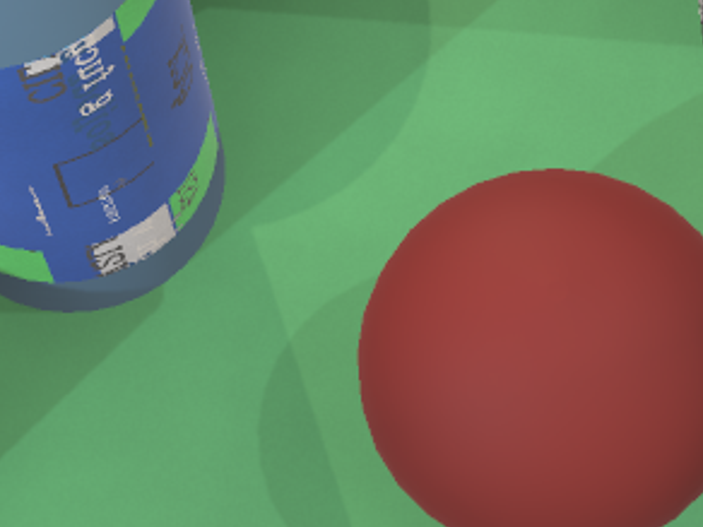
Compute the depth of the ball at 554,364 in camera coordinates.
426mm.
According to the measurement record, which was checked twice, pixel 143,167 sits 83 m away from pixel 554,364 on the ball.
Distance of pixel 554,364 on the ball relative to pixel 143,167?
I think there's been a mix-up: it looks like 83mm, not 83 m.
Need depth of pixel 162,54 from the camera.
441mm.
